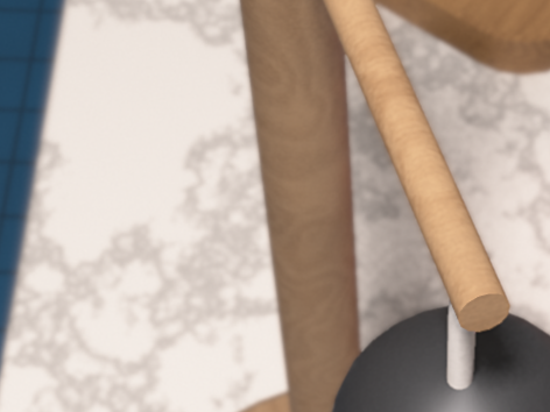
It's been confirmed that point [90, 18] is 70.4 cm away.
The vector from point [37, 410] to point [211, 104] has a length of 12.6 cm.
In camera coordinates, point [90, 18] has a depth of 70.4 cm.
